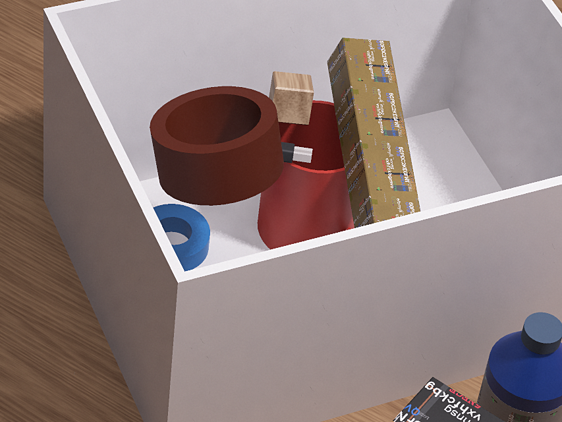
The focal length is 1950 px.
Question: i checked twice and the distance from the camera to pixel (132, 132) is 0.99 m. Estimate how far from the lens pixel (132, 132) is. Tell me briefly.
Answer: Using the given value, 0.99 m.

